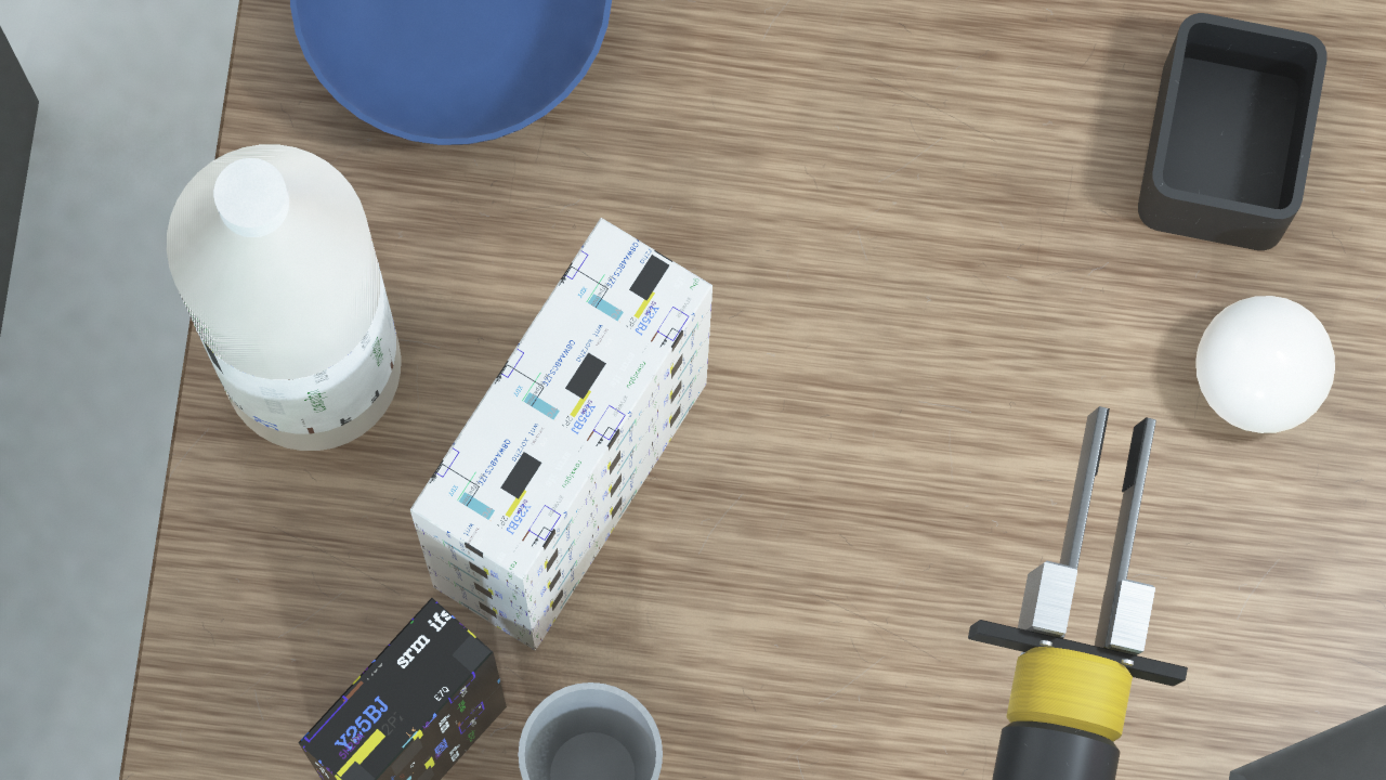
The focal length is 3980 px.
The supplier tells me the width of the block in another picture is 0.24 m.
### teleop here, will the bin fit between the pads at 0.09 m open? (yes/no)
Yes.

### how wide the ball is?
0.07 m.

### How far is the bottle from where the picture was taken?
1.7 m.

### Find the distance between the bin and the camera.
1.98 m.

